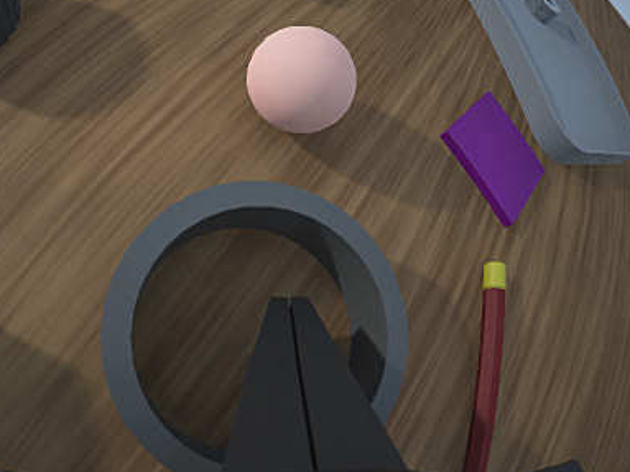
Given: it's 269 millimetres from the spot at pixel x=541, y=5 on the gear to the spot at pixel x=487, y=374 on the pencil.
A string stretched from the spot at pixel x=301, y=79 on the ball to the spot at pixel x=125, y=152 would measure 59 millimetres.
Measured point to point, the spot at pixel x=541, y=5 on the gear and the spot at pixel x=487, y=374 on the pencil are 269 millimetres apart.
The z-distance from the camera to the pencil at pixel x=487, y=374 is 145 millimetres.
